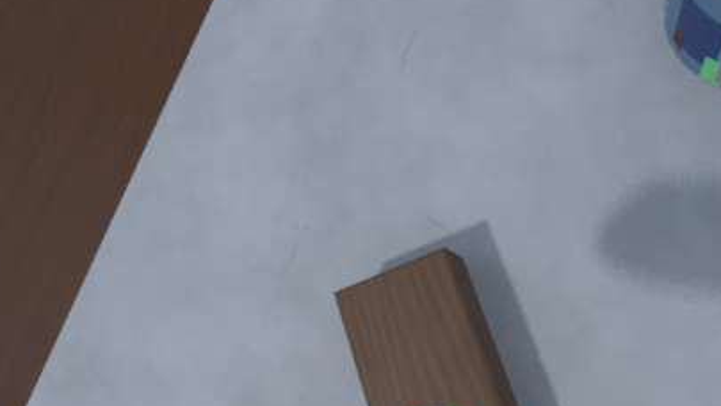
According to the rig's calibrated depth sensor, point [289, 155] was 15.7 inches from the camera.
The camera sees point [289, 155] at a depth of 15.7 inches.
